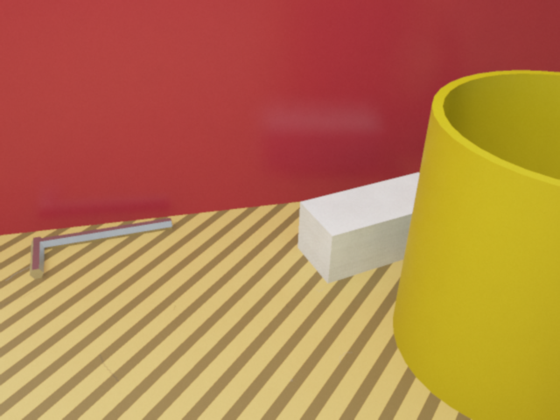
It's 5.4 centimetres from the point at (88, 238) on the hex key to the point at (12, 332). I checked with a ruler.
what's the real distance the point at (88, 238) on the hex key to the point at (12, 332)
5.4 centimetres.
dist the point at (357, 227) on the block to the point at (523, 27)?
Roughly 12.4 centimetres.
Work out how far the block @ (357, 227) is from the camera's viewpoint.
Roughly 21.7 centimetres.
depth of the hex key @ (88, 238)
Roughly 24.1 centimetres.
